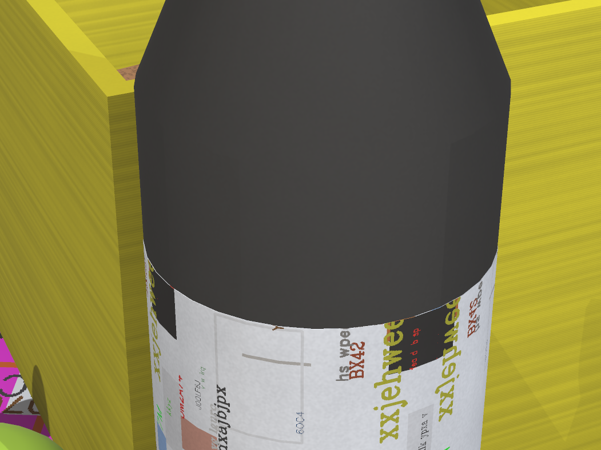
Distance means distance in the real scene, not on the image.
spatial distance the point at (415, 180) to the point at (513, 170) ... 126 mm
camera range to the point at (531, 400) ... 413 mm
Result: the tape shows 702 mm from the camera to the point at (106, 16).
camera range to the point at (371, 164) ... 242 mm
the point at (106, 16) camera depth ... 702 mm
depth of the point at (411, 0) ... 242 mm
